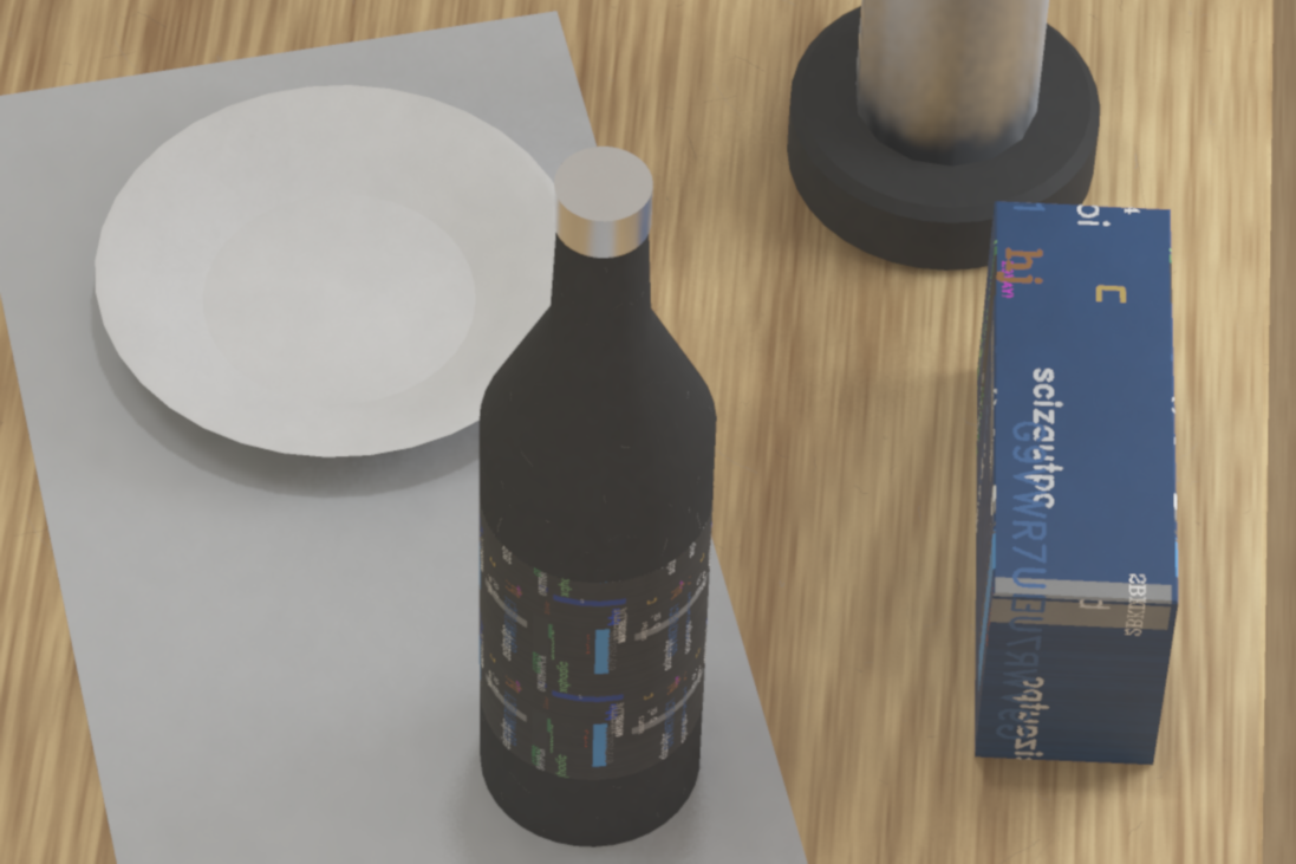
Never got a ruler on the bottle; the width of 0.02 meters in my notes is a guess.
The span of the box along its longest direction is 0.2 meters.
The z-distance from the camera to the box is 1.93 meters.
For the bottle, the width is 0.07 meters.
